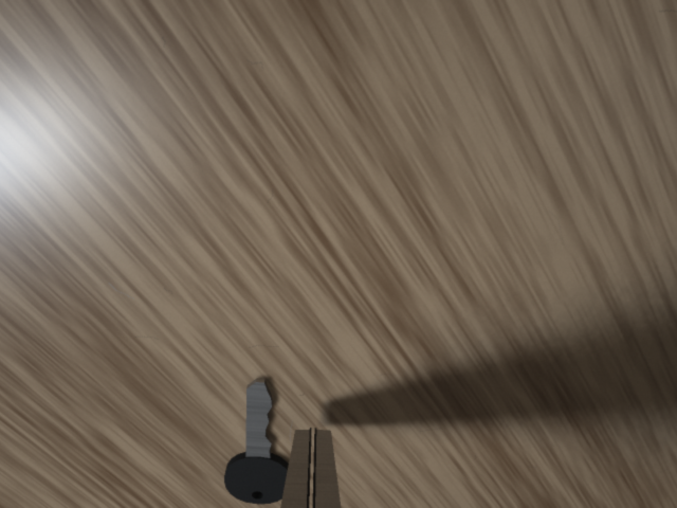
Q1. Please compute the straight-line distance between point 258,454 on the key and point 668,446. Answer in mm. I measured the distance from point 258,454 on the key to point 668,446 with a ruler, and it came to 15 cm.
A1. 150

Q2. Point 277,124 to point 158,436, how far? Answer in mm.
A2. 122

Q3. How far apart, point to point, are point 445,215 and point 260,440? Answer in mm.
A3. 104

